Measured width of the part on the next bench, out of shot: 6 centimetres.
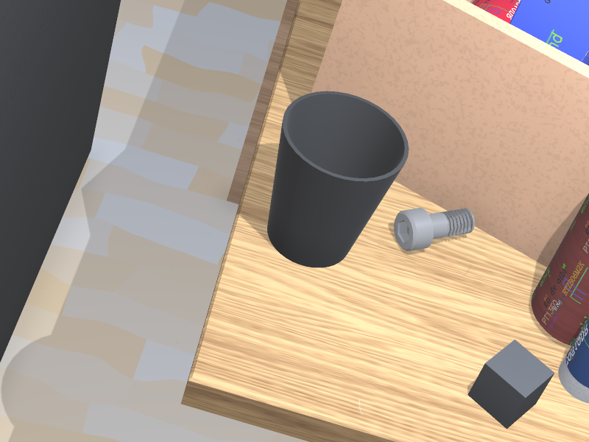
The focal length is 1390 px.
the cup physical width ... 8 centimetres
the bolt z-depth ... 103.2 centimetres
